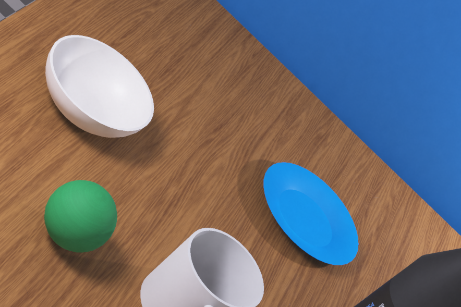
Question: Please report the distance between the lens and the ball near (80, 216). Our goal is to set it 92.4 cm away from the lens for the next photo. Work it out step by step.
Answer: Physical size ≈ 6.5 cm
Edges: (54, 241), (106, 190)
Apparent size = √((106 - 54)² + (241 - 190)²) = 73 px
Focal length ≈ 1030 px
Distance = focal length · physical size / apparent size = 1030 · 6.5 / 73 = 91.7 cm
